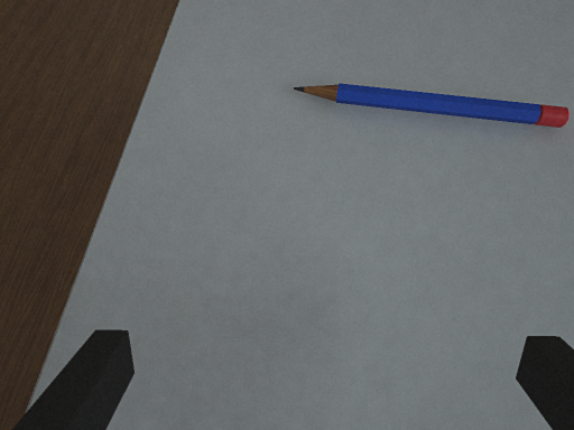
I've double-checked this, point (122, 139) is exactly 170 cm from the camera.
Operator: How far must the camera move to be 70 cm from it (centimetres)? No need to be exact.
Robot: 100
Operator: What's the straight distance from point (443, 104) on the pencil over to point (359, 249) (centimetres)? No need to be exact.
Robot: 12
